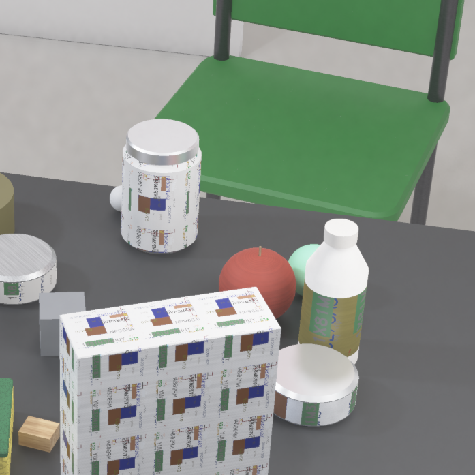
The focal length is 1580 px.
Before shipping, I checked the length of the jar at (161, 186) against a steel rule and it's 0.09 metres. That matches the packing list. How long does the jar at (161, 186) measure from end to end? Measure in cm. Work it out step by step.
Physical size ≈ 9.0 cm, as given
There's nothing to calculate: the length is 9.0 cm.
